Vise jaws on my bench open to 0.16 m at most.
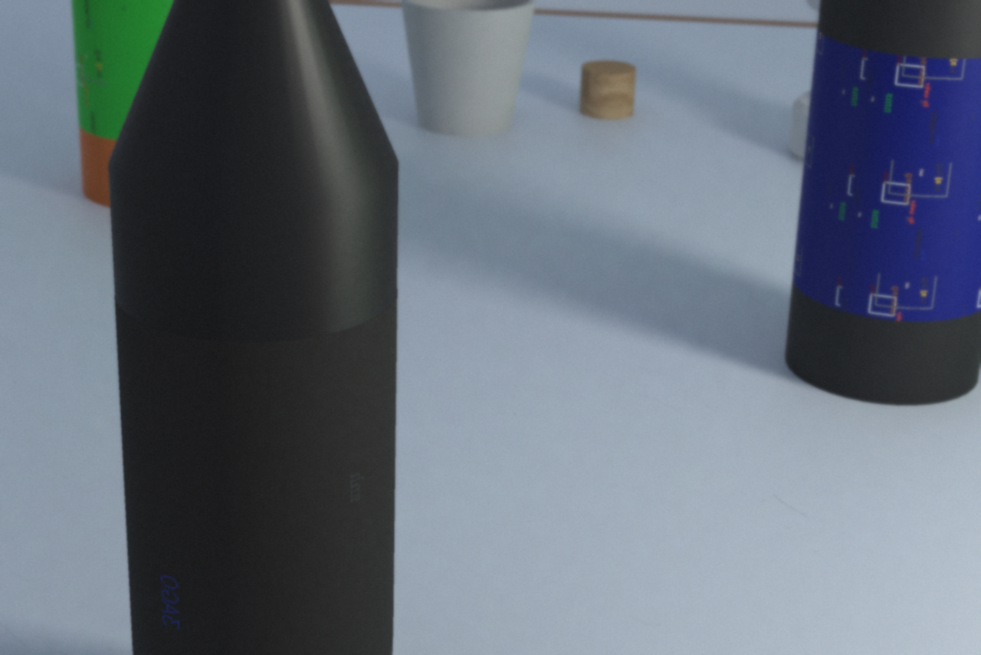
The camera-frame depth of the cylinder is 1.21 m.
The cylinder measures 0.04 m across.
